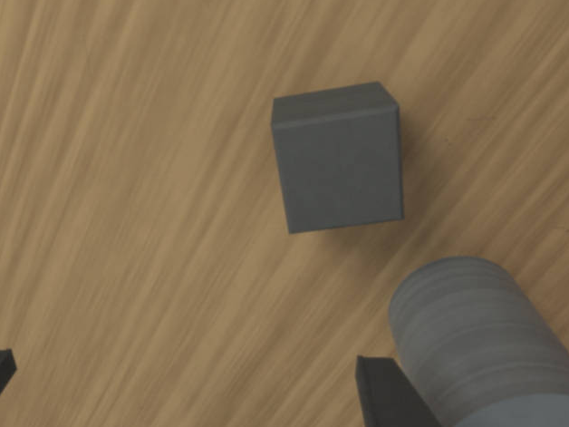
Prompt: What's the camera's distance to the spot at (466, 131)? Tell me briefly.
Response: I'd say 0.158 m.

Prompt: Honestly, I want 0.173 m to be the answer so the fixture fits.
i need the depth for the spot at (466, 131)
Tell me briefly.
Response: 0.158 m from the camera.

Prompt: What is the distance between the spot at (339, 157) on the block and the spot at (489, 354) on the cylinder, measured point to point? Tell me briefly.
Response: Close to 0.069 m.

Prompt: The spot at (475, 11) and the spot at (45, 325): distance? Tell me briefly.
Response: About 0.196 m, straight-line.

